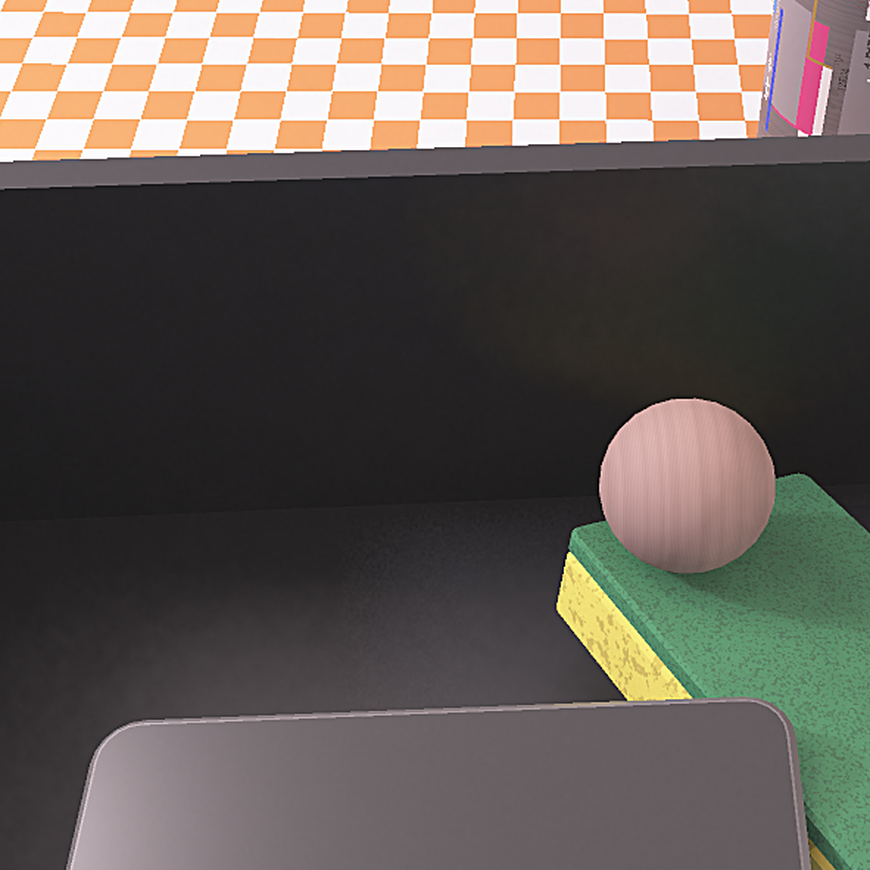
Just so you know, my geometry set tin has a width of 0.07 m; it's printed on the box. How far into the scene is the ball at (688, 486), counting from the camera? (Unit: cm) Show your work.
True size ≈ 3.9 cm
Edge pixels: (599, 486), (775, 486)
Size in the image = 775 - 599 = 176 px
Focal length ≈ 1390 px
Distance = focal length * true size / size in the image = 1390 * 3.9 / 176 = 30.8 cm
